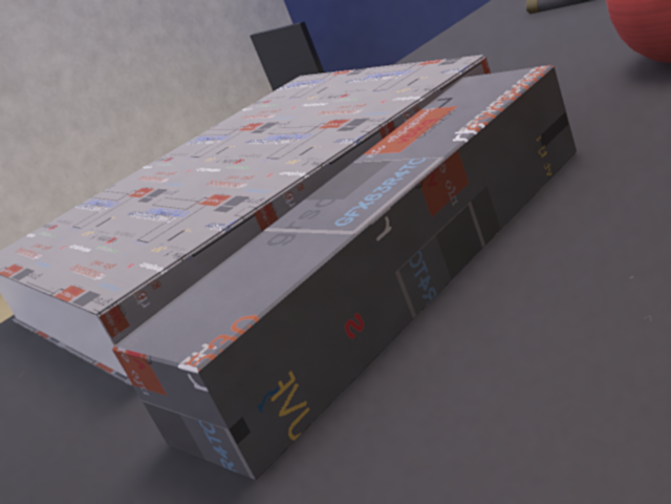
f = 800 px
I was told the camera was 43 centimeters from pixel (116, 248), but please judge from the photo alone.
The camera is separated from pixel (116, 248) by 33.5 centimeters.
